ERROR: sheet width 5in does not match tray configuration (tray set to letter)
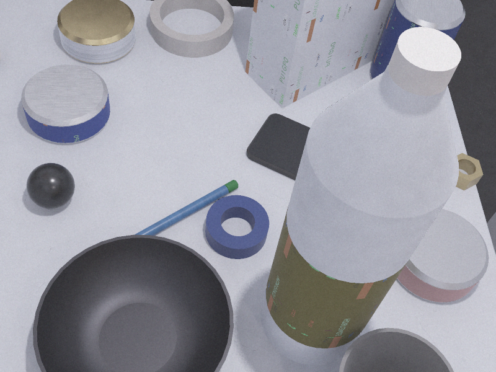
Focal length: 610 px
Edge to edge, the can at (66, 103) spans 3in.
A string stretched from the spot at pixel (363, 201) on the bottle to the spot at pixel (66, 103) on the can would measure 15in.
